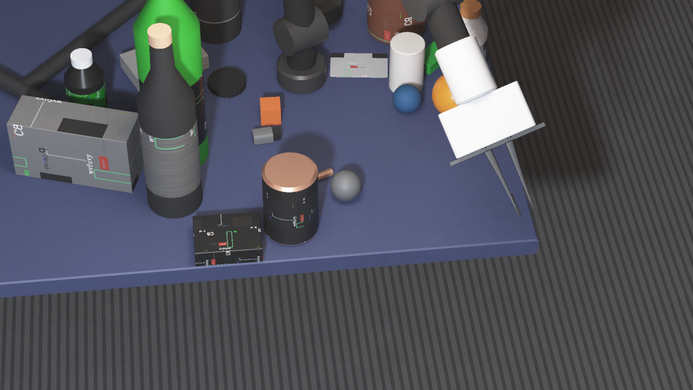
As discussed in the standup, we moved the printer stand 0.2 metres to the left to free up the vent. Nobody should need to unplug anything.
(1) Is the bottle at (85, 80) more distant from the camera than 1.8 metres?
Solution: Yes
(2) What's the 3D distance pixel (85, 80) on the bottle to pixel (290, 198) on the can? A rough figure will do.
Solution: 0.4 metres
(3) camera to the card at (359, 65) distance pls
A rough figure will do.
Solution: 2.5 metres
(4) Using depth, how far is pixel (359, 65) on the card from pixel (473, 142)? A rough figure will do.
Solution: 0.5 metres
